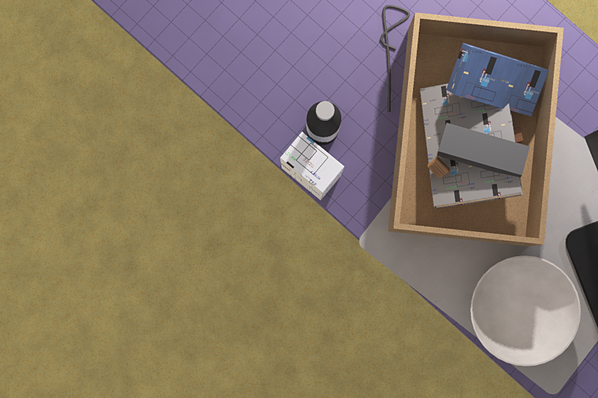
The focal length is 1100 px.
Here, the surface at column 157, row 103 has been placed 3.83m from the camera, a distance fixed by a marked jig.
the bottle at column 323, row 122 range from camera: 2.47m
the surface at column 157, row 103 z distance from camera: 3.83m
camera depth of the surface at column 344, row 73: 2.74m
